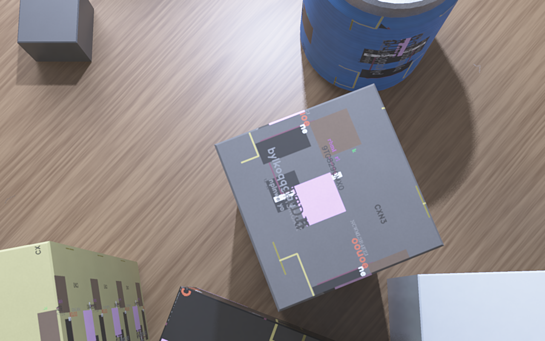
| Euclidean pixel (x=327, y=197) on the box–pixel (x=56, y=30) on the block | 25.2 cm |
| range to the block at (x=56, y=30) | 44.7 cm |
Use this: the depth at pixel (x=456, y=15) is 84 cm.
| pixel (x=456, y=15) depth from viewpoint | 84 cm |
